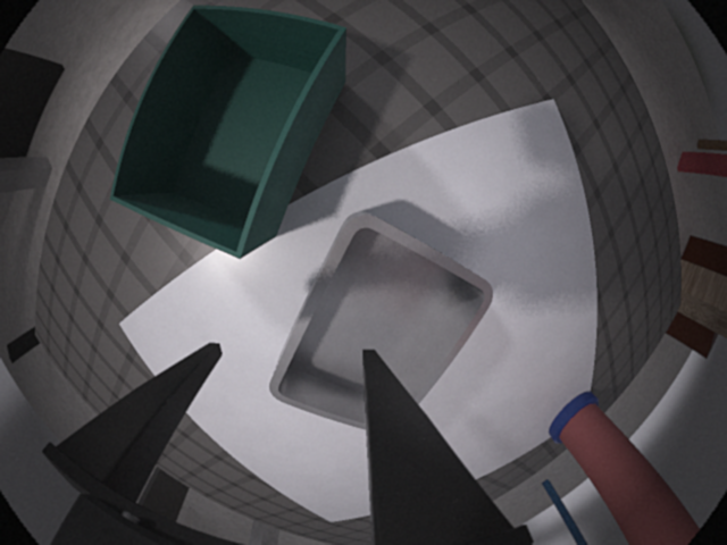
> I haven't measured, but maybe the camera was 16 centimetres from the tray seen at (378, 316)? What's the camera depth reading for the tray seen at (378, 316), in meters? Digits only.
0.188
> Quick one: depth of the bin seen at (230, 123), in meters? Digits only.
0.143
